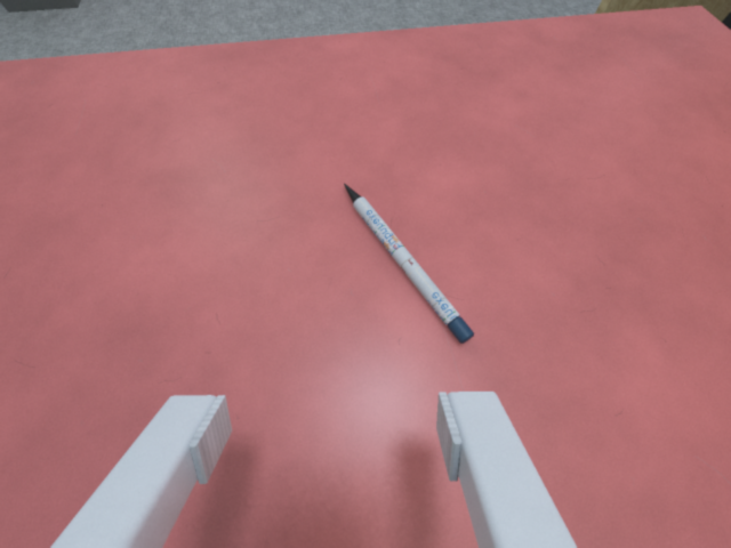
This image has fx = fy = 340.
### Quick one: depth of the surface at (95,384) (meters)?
0.163 m.

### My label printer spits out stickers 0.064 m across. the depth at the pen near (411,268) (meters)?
0.185 m.

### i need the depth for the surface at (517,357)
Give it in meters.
0.172 m.

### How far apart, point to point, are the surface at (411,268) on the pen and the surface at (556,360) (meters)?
0.086 m.

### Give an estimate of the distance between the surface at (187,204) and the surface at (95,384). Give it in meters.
0.11 m.

